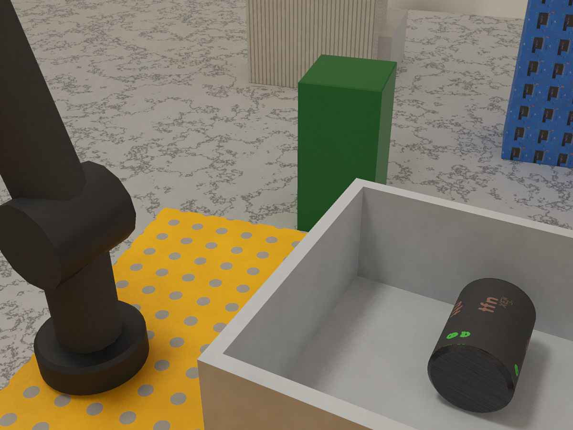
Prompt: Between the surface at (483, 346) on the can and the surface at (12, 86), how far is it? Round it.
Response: 42 centimetres

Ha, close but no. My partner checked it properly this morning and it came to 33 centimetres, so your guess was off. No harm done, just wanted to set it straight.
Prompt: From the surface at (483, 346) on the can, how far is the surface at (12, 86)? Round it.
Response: 33 centimetres

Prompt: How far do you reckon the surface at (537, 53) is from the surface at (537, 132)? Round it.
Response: 26 centimetres

